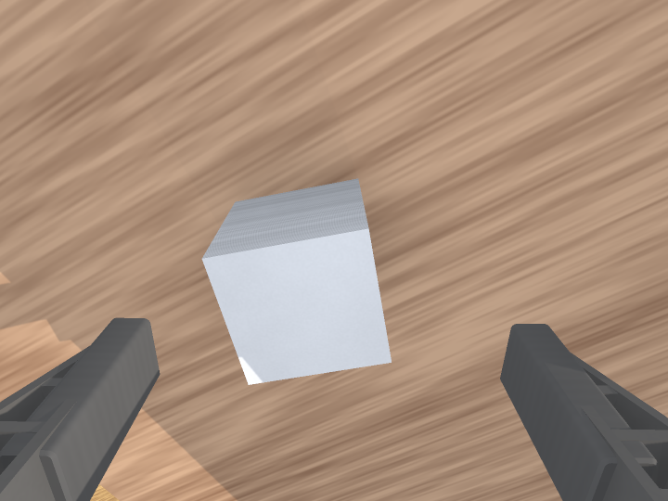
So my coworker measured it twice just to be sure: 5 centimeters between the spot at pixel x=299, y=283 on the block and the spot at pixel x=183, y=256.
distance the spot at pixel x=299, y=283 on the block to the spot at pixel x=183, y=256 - 5 centimeters
